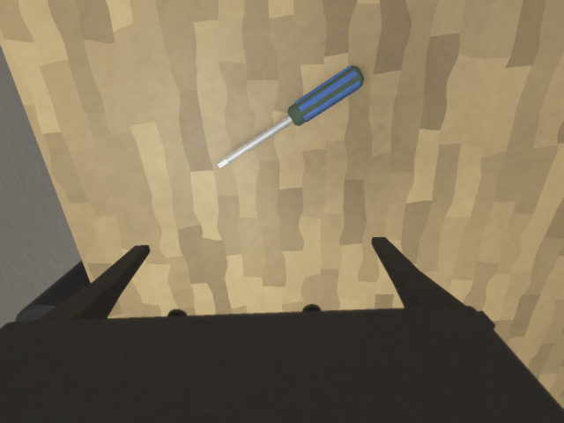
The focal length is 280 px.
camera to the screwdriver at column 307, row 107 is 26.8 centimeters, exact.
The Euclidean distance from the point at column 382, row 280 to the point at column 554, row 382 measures 36.4 centimeters.
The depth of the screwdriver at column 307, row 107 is 26.8 centimeters.
